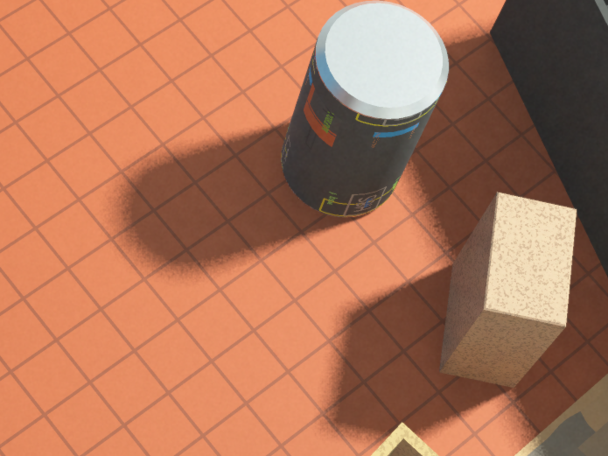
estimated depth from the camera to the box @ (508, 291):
786 mm
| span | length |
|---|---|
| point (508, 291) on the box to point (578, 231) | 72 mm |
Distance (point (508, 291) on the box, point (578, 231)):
72 mm
